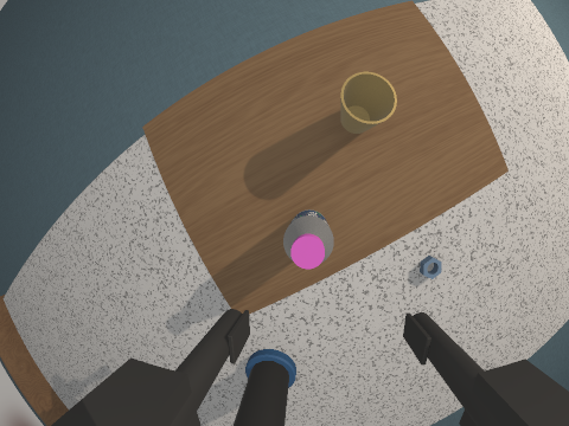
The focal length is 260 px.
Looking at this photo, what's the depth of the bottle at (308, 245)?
0.226 m
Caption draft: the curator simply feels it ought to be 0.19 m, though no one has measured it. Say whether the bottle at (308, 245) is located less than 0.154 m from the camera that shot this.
nope
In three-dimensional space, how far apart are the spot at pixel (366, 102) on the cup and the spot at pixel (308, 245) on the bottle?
0.241 m
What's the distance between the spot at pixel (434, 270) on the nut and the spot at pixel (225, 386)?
0.446 m
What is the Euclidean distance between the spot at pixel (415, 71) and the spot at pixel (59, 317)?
0.964 m
